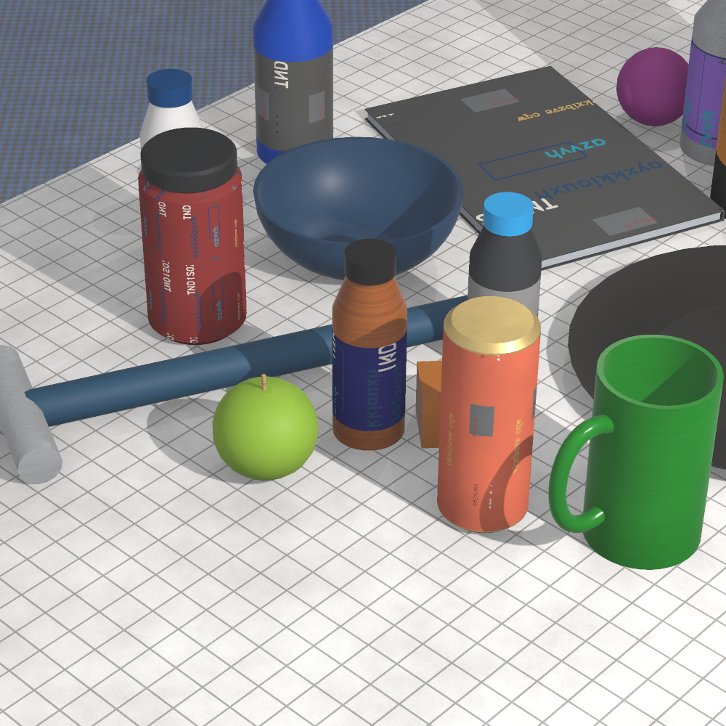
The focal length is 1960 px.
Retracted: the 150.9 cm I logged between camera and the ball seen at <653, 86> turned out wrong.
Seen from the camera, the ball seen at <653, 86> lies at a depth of 147.4 cm.
